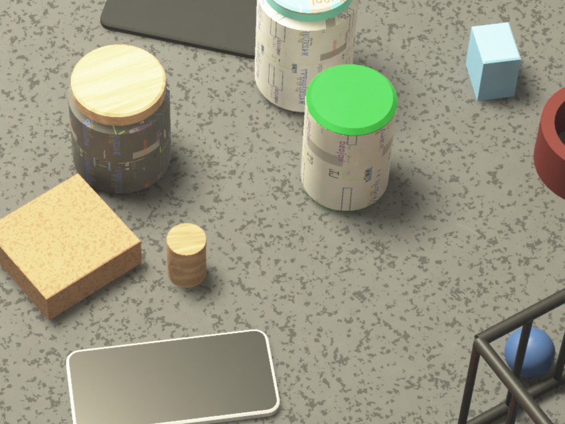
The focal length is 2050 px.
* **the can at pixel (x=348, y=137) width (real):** 0.07 metres
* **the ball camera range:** 1.59 metres
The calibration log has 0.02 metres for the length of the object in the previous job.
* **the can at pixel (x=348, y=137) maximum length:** 0.13 metres
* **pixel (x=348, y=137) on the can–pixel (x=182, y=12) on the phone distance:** 0.27 metres
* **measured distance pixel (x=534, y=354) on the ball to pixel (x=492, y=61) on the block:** 0.29 metres
